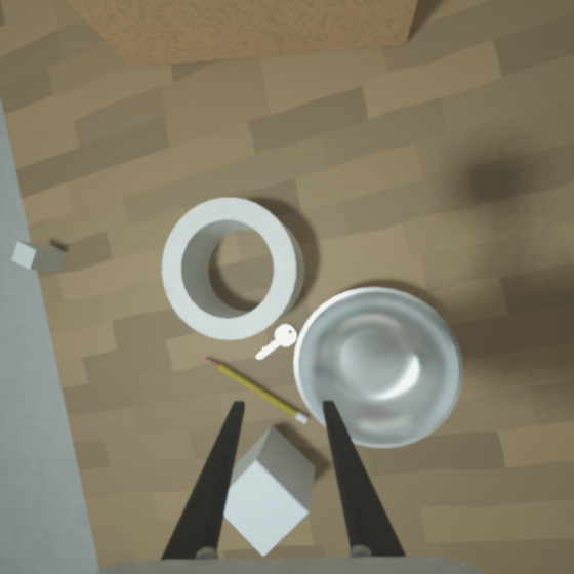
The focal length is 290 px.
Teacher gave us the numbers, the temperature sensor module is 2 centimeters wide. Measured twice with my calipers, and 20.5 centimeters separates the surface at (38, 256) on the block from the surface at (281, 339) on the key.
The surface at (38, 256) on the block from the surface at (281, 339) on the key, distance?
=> 20.5 centimeters.
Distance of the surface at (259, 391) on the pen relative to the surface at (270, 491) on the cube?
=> 6.3 centimeters.
